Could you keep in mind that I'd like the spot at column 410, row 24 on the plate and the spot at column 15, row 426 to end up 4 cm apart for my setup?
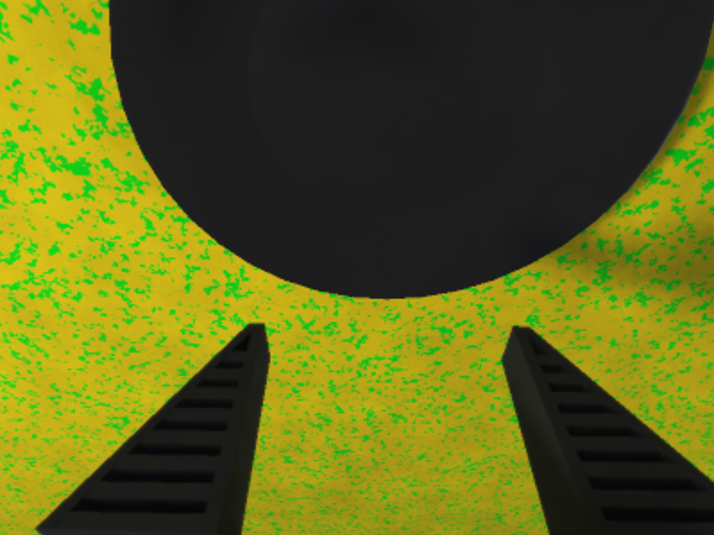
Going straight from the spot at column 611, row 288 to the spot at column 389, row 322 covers 15.8 cm.
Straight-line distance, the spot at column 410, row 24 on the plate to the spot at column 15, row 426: 50.3 cm.
